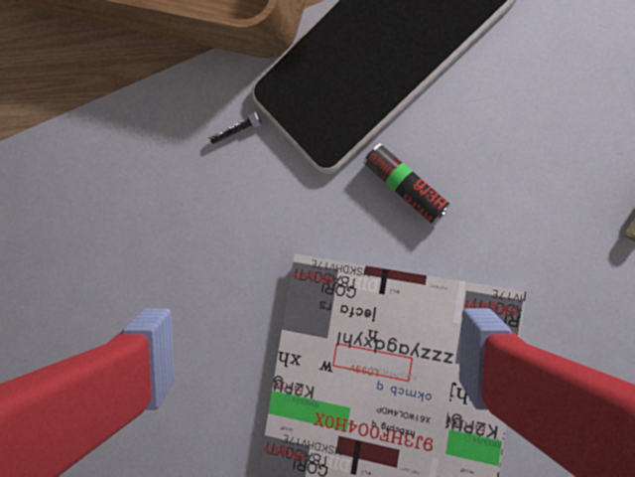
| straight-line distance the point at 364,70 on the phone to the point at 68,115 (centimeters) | 18.9 |
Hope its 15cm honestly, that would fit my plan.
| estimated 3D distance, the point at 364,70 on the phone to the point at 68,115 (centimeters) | 18.9 |
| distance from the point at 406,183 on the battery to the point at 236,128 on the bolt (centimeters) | 10.4 |
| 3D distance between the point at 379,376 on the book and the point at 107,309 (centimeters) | 16.9 |
